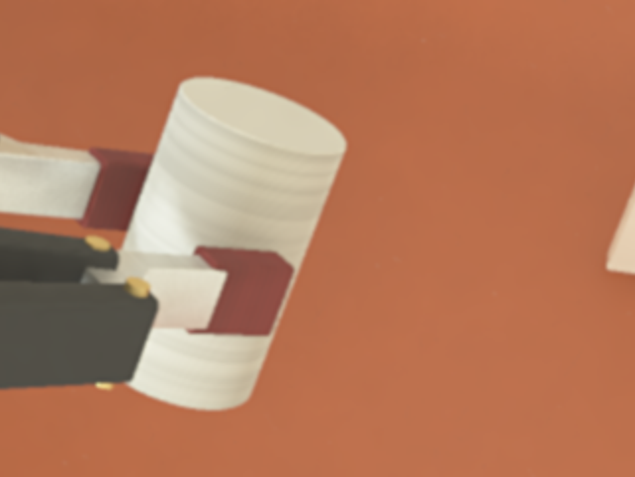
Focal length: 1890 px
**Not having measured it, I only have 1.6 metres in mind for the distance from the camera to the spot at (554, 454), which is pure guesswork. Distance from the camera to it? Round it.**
about 1.33 metres

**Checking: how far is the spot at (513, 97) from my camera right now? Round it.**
about 1.43 metres

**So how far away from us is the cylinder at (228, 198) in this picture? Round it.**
about 0.36 metres

